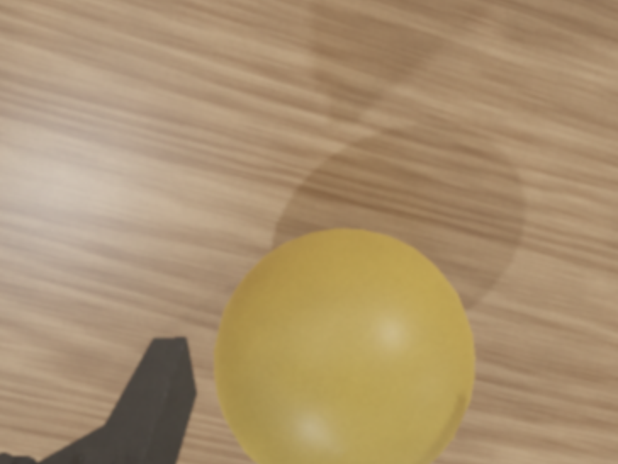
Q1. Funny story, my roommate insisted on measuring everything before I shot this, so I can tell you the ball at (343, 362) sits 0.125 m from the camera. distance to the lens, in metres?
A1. The camera is 0.125 m from the ball at (343, 362).

